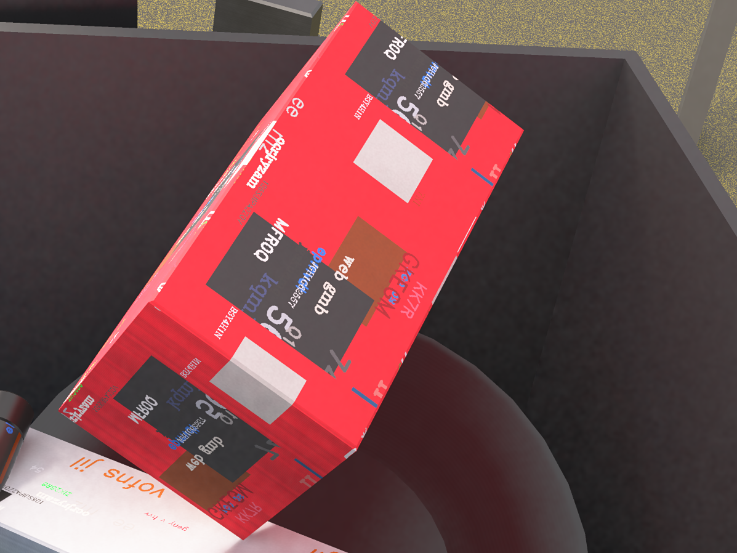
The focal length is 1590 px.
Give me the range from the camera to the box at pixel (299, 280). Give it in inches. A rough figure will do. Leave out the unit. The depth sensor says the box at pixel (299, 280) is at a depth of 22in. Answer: 22
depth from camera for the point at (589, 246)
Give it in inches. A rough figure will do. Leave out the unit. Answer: 32
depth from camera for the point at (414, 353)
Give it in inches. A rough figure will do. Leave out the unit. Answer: 30
